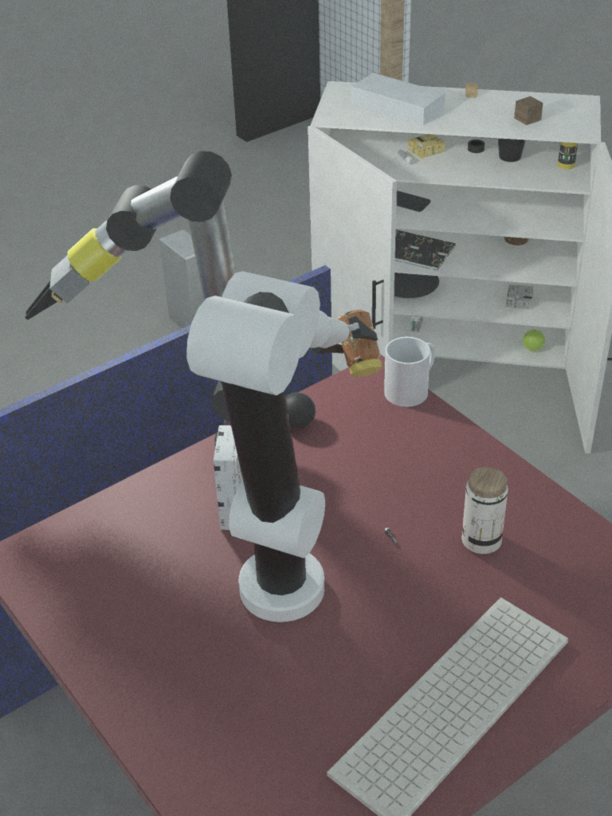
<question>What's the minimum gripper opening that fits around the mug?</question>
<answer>approximately 0.08 metres</answer>
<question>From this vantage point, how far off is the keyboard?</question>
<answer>approximately 1.74 metres</answer>
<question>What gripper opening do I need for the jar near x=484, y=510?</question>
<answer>approximately 0.07 metres</answer>
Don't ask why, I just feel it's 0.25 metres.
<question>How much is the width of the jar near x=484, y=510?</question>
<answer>approximately 0.07 metres</answer>
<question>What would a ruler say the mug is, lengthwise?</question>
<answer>approximately 0.14 metres</answer>
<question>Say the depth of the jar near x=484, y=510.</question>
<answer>approximately 1.93 metres</answer>
